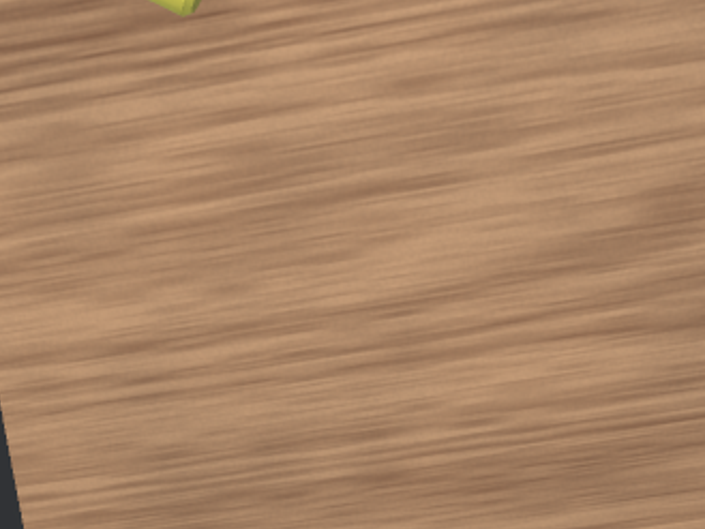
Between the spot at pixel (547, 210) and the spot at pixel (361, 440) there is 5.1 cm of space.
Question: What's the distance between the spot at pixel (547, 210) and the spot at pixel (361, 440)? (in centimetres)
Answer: 5.1 cm

